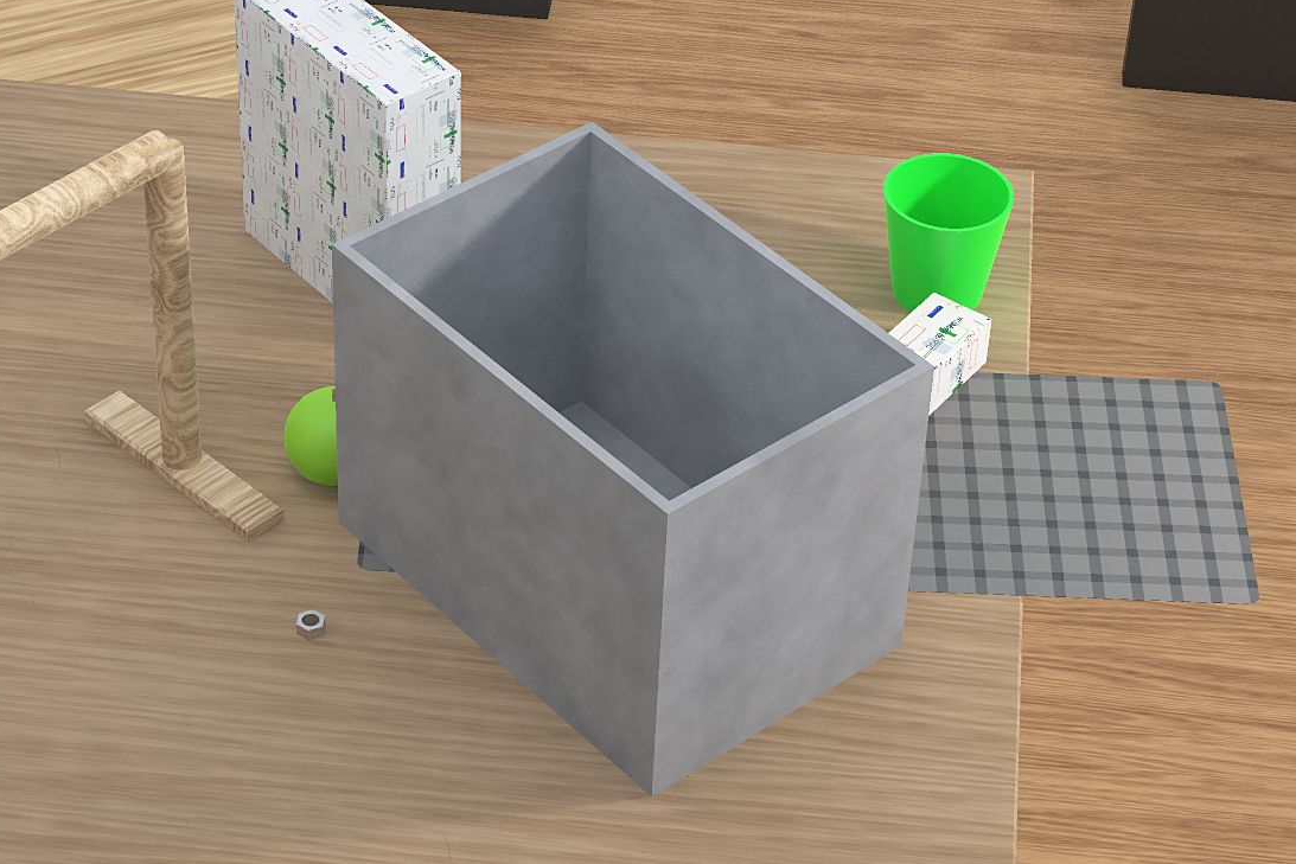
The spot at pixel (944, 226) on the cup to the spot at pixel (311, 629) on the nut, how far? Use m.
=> Approximately 0.56m.
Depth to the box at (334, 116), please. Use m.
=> Approximately 2.23m.
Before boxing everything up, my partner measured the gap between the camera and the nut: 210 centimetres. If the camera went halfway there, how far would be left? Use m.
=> 1.05m.
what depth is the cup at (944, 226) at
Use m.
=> Approximately 2.38m.
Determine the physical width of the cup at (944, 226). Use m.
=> Approximately 0.08m.
